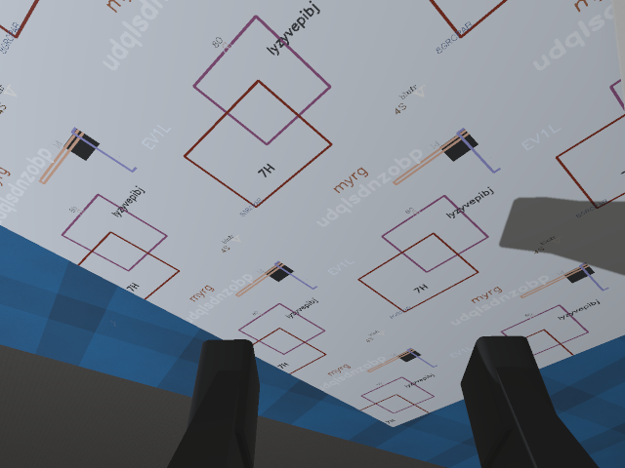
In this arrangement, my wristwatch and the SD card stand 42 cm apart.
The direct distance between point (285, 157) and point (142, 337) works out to 11 cm.
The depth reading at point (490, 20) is 12 cm.
